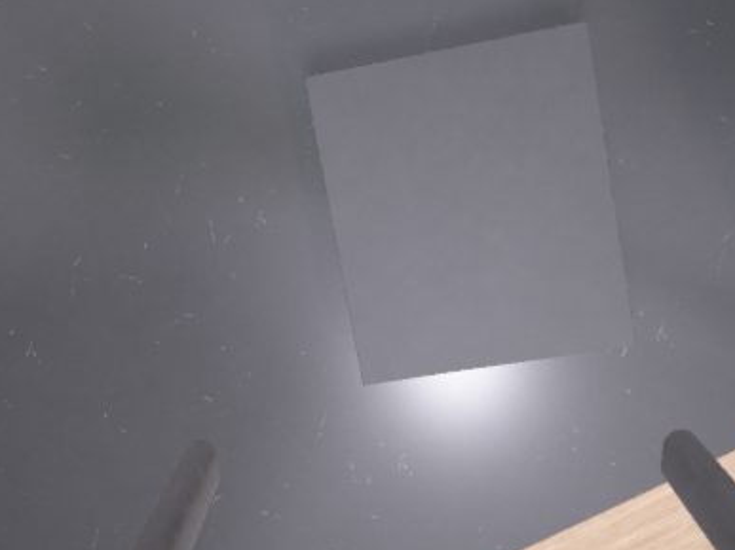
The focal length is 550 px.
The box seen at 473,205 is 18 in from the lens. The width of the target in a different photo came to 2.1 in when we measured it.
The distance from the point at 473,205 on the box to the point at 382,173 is 3.2 in.
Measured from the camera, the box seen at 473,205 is 18 in away.
